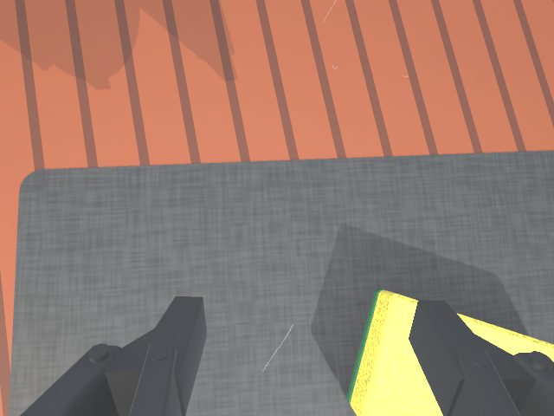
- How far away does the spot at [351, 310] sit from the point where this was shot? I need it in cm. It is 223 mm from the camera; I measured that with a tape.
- 22.3 centimeters.
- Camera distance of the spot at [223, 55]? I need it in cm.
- 24.2 centimeters.
